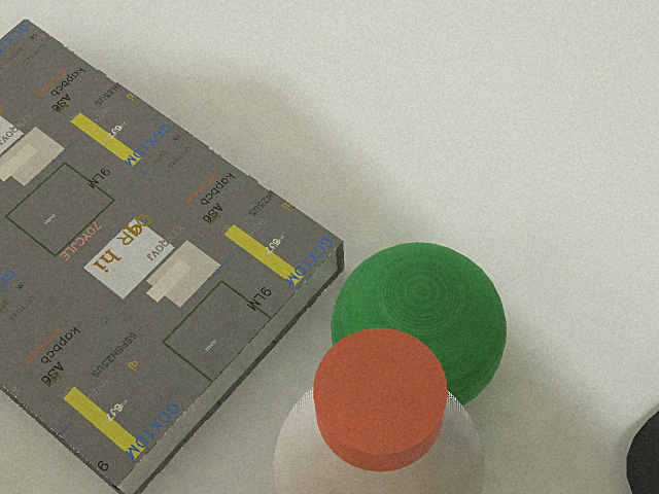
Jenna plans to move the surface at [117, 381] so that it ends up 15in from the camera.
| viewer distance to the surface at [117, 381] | 16in |
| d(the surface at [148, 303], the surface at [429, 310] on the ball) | 5in |
